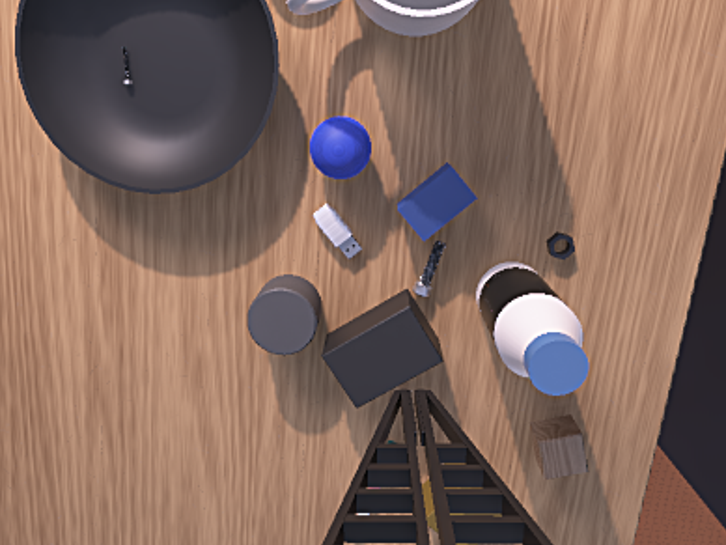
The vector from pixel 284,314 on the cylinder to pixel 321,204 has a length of 8.1cm.
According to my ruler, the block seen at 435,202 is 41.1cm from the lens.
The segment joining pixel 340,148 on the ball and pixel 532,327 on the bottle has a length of 15.6cm.
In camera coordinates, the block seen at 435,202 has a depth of 41.1cm.
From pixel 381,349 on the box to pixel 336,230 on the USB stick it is 8.6cm.
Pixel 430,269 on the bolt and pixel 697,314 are 82cm apart.
